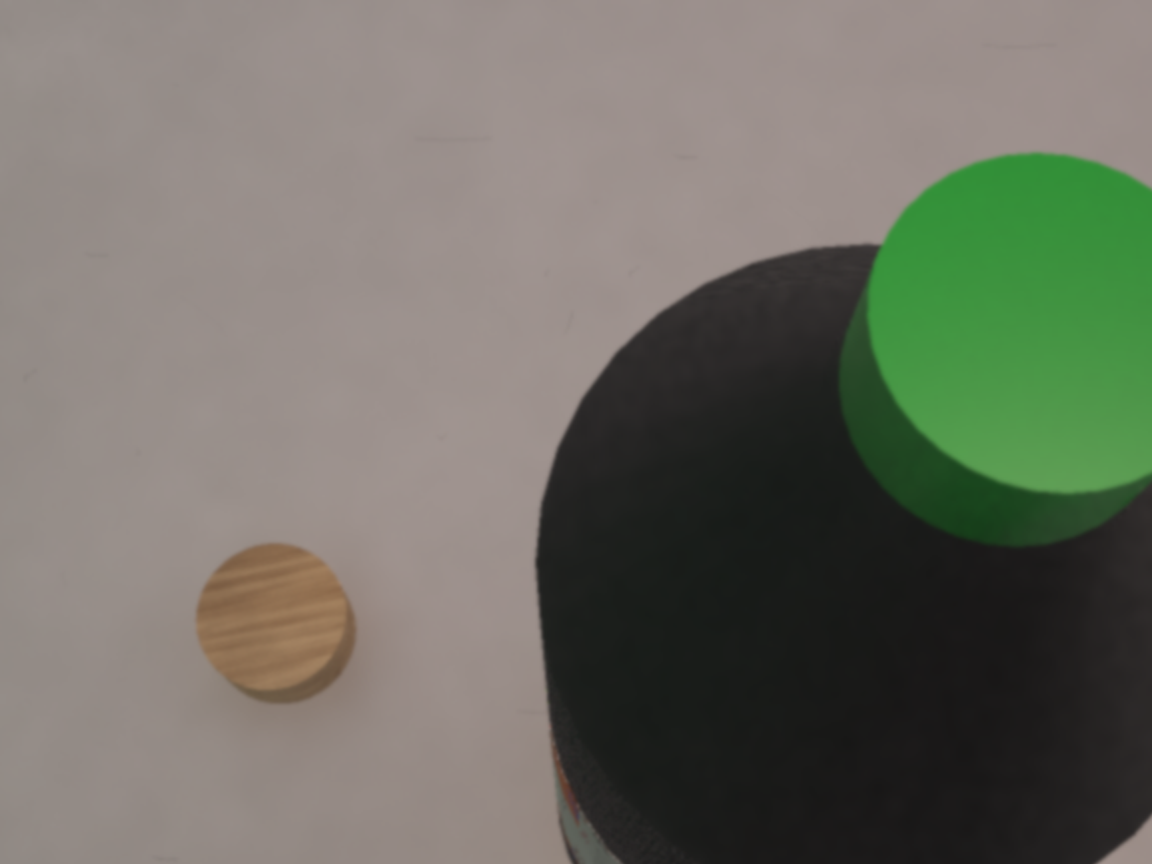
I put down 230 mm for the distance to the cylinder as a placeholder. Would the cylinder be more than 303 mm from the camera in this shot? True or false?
true

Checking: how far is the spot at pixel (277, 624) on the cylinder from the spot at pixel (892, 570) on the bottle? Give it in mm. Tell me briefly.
Somewhere around 289 mm.

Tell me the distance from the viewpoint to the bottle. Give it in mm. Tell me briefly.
160 mm or so.

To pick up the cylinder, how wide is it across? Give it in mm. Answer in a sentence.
That'd be about 41 mm.

